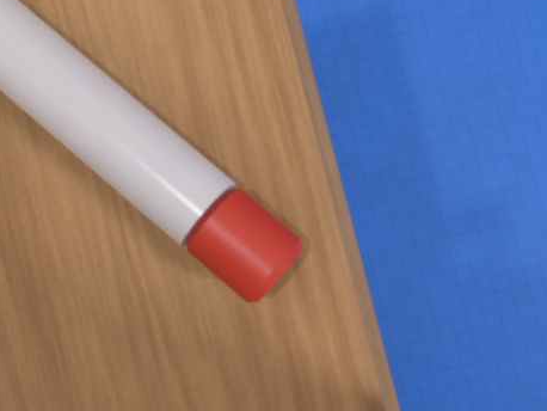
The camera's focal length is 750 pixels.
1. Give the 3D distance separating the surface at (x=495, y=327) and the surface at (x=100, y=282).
26.9 inches.
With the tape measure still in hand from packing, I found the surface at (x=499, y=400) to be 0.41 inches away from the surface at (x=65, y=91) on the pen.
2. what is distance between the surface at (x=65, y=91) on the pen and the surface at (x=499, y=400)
I think there's been a mix-up: it looks like 28.4 inches, not 0.41 inches.
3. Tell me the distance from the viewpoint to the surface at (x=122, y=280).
4.1 inches.
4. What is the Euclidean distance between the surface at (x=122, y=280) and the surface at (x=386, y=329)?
26.4 inches.
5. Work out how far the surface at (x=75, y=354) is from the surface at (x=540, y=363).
27.5 inches.
